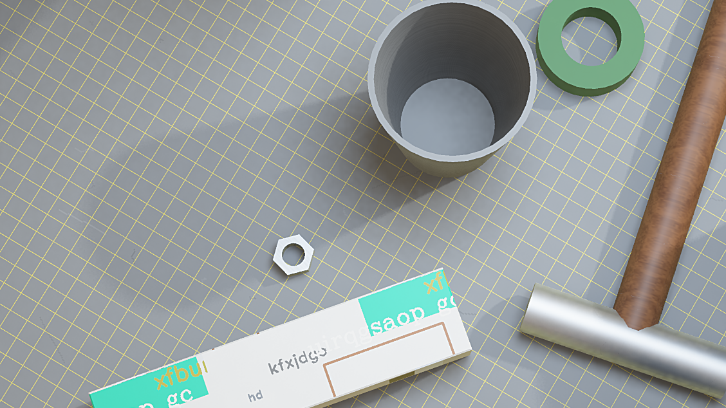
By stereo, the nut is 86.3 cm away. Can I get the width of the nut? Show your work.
Distance from the camera ≈ 86.3 cm (as stated)
Opposite edges: (278, 240), (309, 271)
Apparent span = √((309 - 278)² + (271 - 240)²) = 44 px
Focal length ≈ 1750 px
Real span = distance from the camera · apparent span / focal length = 86.3 · 44 / 1750 = 2.2 cm
